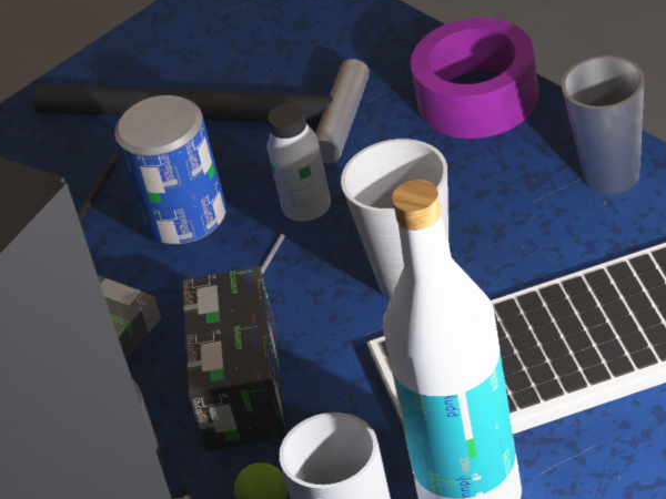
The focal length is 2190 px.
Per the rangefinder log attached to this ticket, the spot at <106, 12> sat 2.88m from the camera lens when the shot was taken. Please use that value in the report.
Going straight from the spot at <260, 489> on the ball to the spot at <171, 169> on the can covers 0.27m.
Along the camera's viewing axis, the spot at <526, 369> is 1.41m out.
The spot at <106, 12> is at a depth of 2.88m.
